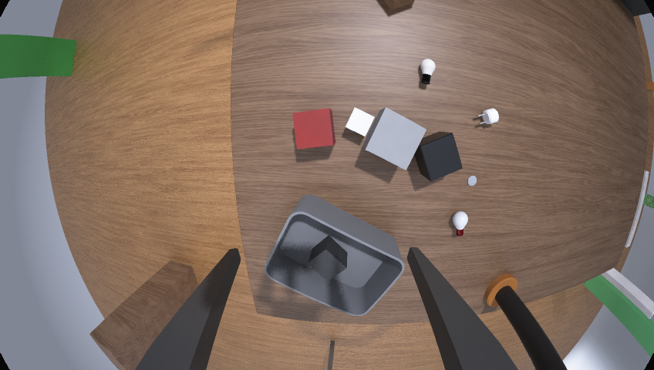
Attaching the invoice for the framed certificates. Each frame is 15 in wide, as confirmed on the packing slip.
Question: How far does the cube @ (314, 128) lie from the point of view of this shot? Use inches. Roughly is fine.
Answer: 12

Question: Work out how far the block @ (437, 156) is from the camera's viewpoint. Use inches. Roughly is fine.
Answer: 12

